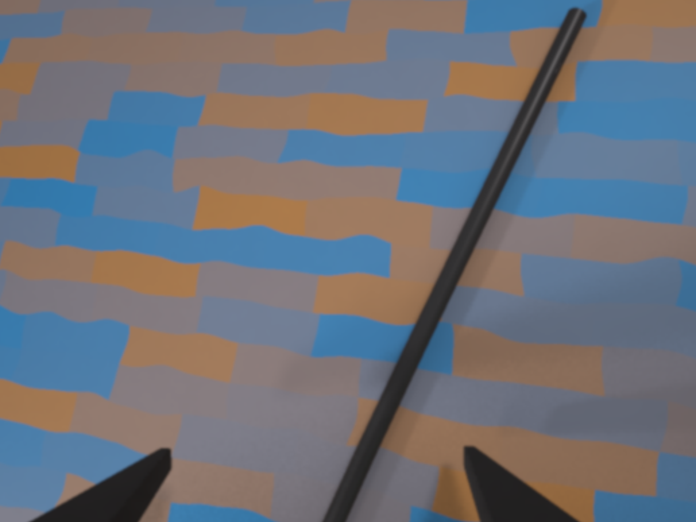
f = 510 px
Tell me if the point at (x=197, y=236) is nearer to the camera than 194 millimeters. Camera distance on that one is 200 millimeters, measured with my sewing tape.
no

